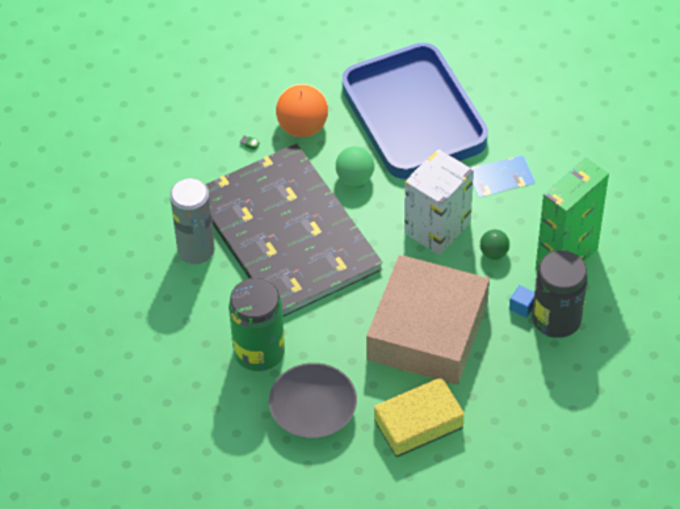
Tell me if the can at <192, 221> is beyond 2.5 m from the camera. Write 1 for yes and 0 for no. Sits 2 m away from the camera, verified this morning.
0
